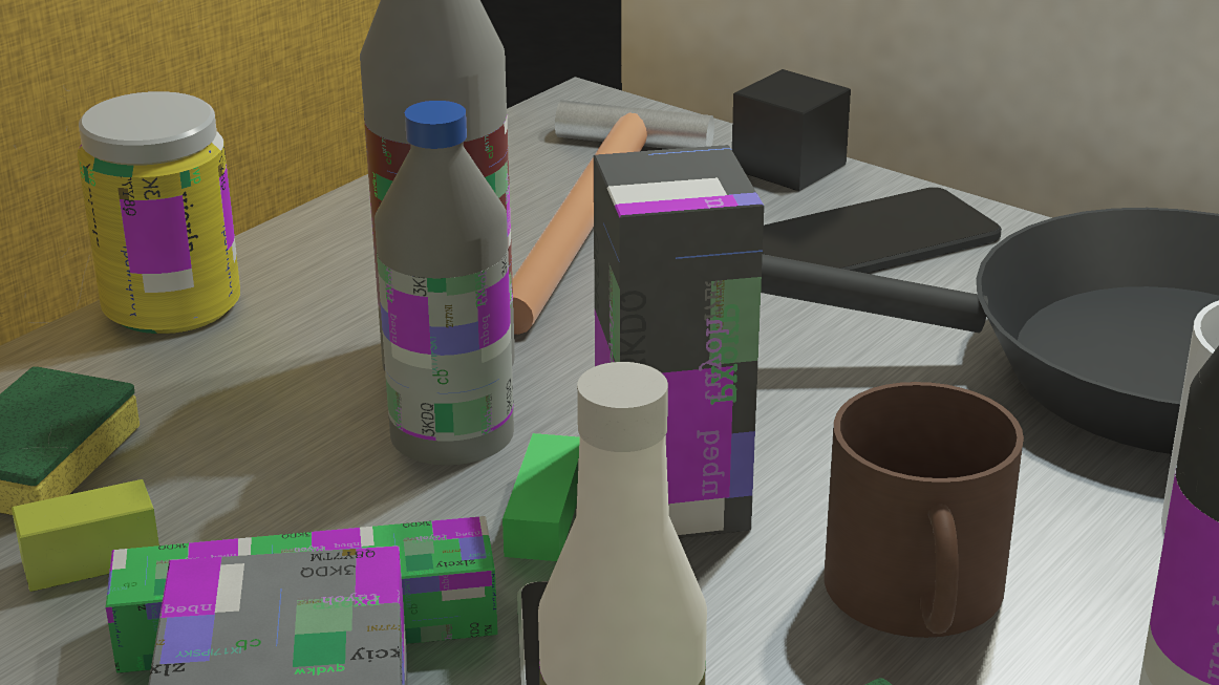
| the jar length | 14cm |
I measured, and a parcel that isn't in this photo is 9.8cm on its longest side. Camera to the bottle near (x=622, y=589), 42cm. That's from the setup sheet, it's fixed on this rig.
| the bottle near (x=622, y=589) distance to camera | 42cm |
